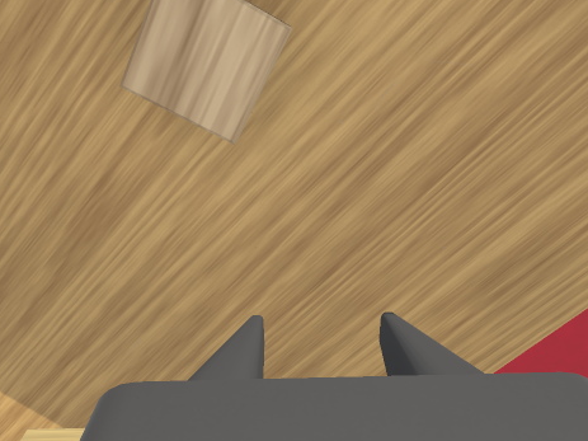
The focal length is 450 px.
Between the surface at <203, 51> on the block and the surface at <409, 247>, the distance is 14.5 centimetres.
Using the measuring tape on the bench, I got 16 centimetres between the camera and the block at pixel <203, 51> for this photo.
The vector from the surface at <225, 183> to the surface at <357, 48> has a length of 8.9 centimetres.
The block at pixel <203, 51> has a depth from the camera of 16 centimetres.
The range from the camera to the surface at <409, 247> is 24.6 centimetres.
